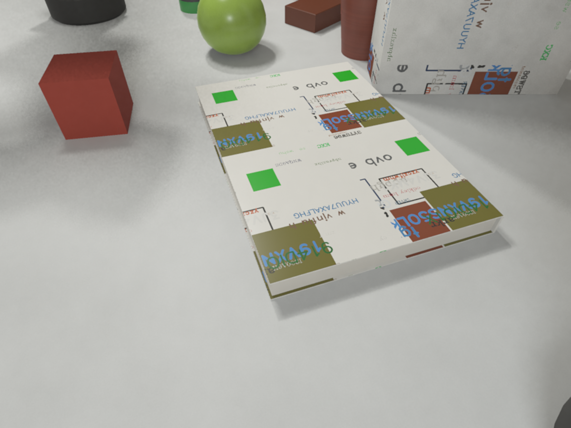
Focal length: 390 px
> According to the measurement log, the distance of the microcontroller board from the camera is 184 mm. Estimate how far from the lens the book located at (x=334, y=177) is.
280 mm, roughly.
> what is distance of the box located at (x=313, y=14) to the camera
It's 486 mm away.
